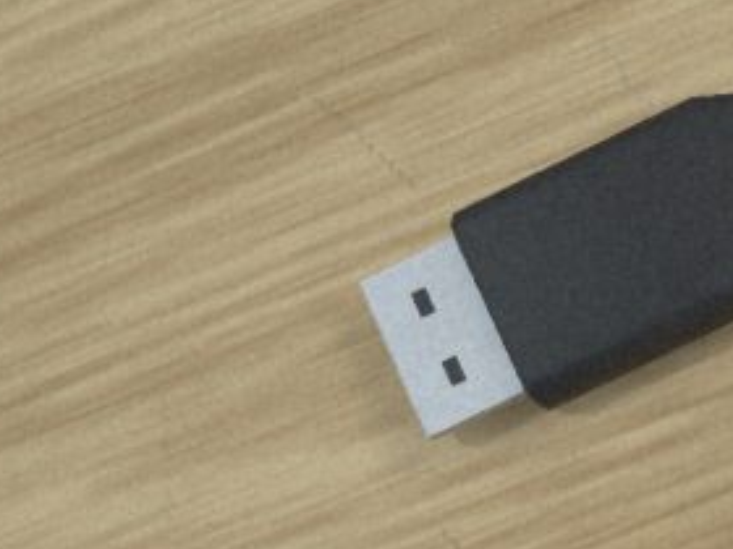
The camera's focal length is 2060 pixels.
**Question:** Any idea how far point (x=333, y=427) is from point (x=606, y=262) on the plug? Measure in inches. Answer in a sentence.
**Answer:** It's about 1 in.

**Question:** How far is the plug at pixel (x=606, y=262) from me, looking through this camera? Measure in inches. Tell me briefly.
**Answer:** Close to 6 in.

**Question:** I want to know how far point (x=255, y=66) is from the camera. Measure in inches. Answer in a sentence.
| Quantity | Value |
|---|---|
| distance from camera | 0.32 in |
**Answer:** Roughly 7 in. The 0.32 in figure must have the wrong number or unit.

